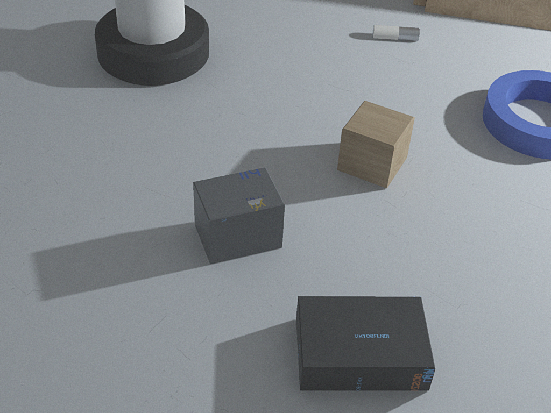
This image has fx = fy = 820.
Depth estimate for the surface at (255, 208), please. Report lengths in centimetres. about 63.4 centimeters
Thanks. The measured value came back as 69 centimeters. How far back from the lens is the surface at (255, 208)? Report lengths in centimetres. 69 centimeters
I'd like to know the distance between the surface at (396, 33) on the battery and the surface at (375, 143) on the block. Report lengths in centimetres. about 26.1 centimeters
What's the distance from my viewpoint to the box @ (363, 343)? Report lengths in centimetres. about 62.3 centimeters
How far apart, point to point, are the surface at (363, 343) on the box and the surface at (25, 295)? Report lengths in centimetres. about 28.2 centimeters
